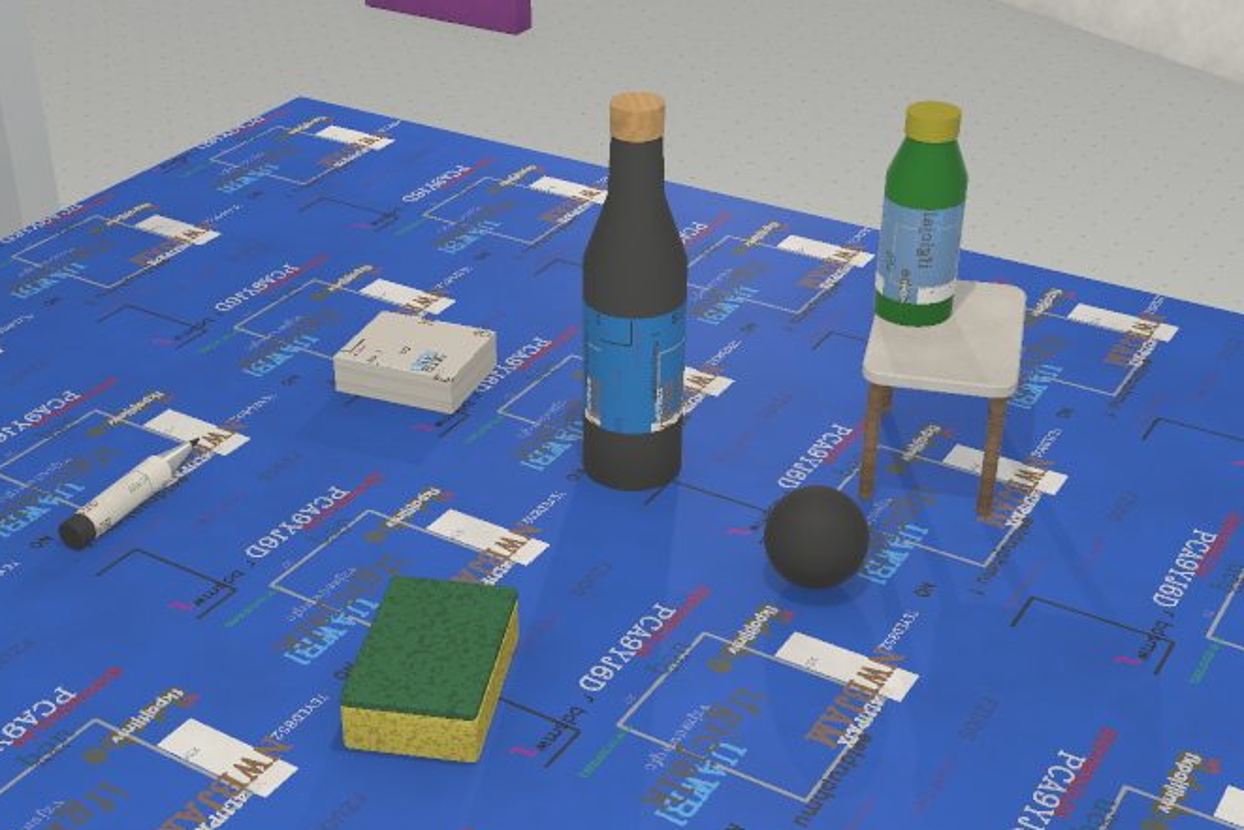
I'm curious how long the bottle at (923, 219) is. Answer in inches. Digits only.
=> 5.1
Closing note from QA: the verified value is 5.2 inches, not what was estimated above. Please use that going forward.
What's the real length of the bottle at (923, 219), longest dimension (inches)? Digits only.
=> 5.2
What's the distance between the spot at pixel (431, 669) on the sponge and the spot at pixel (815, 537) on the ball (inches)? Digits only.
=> 8.9
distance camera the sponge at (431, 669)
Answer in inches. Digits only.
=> 35
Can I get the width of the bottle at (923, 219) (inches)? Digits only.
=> 1.8
